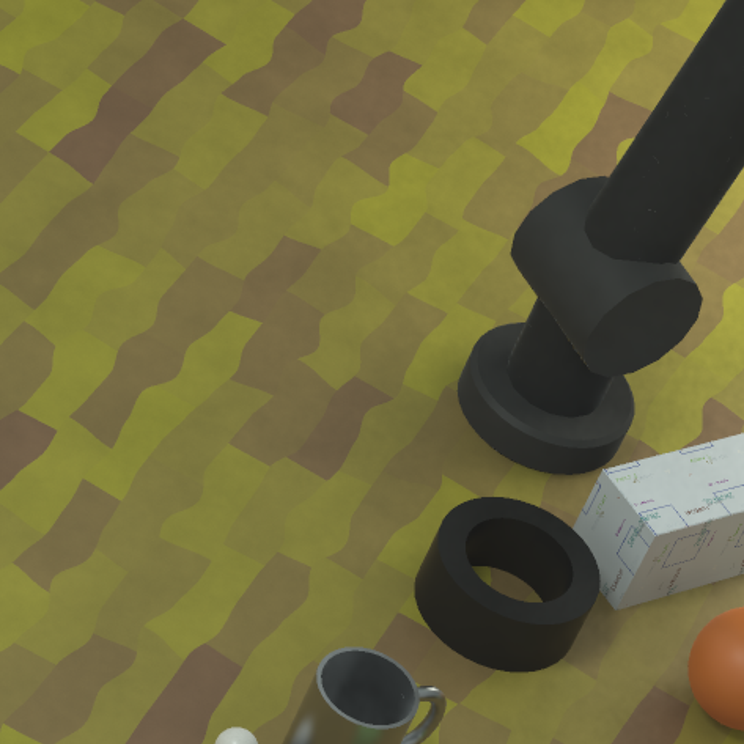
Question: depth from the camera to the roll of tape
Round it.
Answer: 278 cm

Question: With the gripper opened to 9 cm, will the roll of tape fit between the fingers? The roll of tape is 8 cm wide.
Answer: yes

